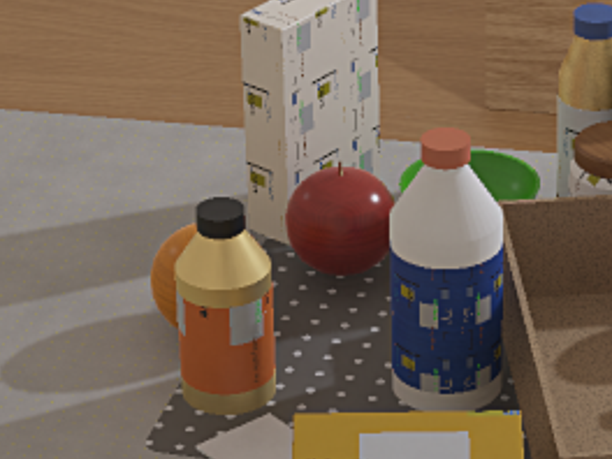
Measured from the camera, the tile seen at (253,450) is 6 feet away.
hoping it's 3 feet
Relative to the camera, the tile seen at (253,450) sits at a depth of 6 feet.
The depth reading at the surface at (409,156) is 7 feet.
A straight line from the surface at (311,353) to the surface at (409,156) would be 1 foot long.
